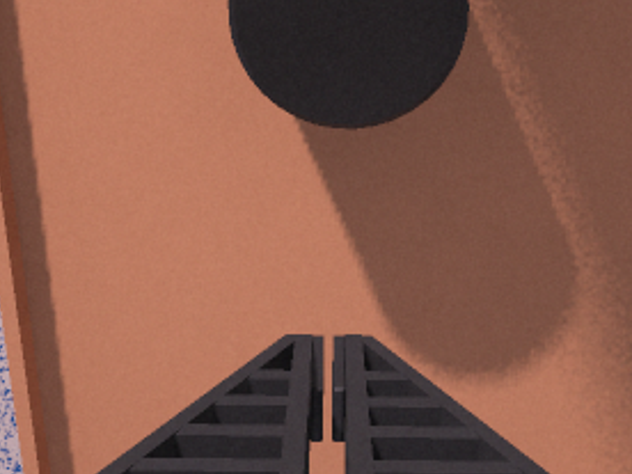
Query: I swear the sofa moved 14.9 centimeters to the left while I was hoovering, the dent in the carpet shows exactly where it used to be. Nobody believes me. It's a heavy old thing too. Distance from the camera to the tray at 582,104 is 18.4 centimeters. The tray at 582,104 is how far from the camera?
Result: 18.4 centimeters from the camera.
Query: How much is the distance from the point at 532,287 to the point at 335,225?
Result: I get 3.7 centimeters.
